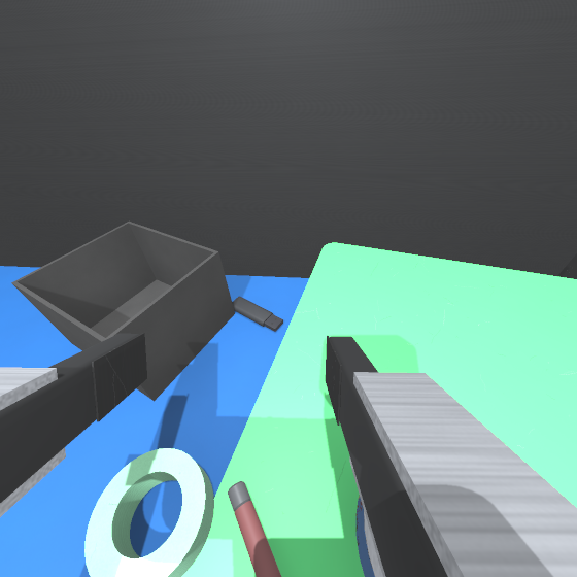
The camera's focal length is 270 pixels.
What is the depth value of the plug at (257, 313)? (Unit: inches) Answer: 9.3
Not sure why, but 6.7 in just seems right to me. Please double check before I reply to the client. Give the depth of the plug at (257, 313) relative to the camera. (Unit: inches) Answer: 9.3
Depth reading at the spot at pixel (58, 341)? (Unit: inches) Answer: 9.1
